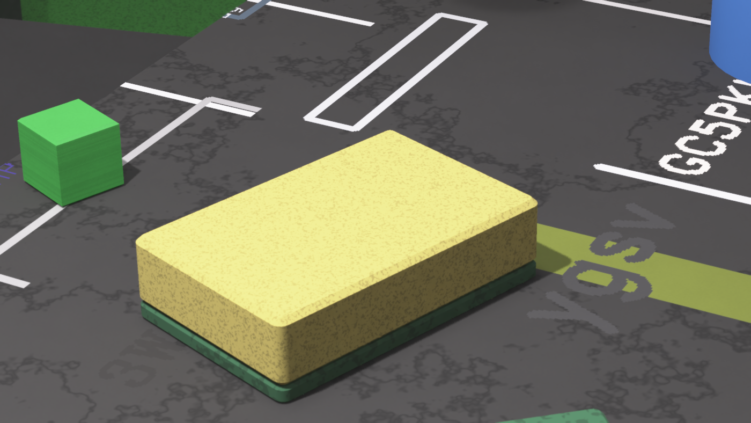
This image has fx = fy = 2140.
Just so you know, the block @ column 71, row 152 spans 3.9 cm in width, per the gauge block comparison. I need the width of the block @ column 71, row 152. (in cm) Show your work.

Real span = 3.9 cm, as given
There's nothing to calculate: the width is 3.9 cm.
